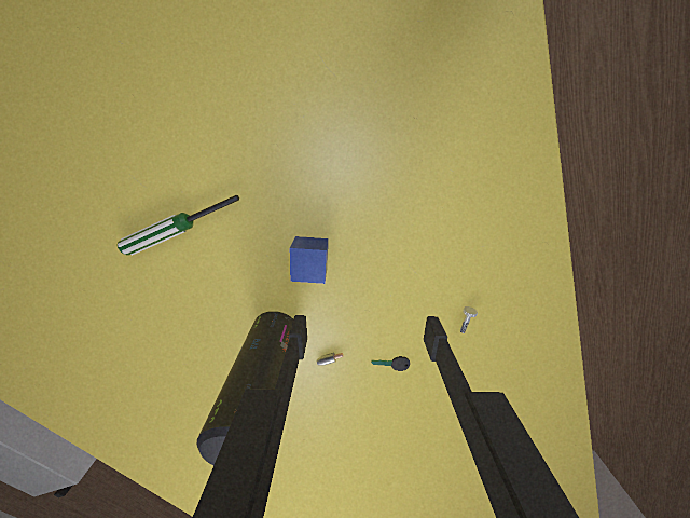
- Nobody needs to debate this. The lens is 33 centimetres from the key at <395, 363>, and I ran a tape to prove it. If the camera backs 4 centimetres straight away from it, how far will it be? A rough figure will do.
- 37 centimetres
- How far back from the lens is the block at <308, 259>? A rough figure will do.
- 24 centimetres
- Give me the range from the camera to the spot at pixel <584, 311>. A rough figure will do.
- 143 centimetres
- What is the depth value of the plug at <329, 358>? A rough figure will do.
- 32 centimetres
